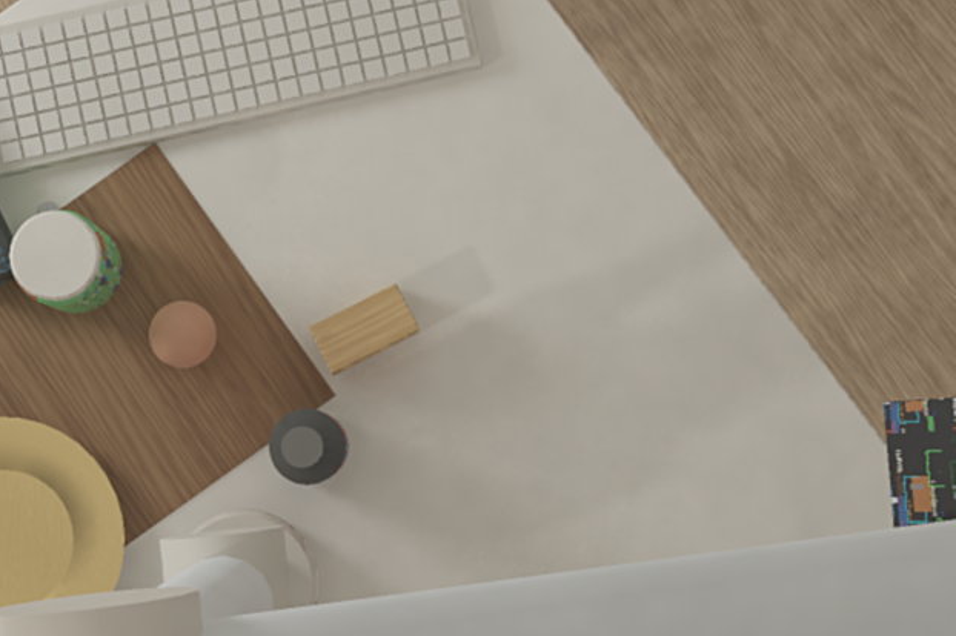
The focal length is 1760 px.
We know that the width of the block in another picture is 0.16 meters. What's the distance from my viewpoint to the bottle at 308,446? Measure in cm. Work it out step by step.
Physical size: about 5.8 cm
Edges: (280, 419), (334, 473)
Size in pixels = sqrt((334 - 280)^2 + (473 - 419)^2) = 76 px
Distance from the camera = focal length * physical size / size in pixels = 1760 * 5.8 / 76 = 134.3 cm
